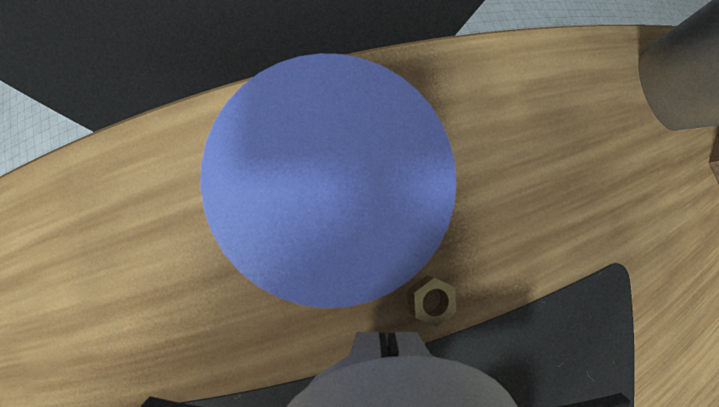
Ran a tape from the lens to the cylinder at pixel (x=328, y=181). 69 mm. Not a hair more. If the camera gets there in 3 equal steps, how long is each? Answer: 23 mm
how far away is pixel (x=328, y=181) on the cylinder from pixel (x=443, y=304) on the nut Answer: 61 mm
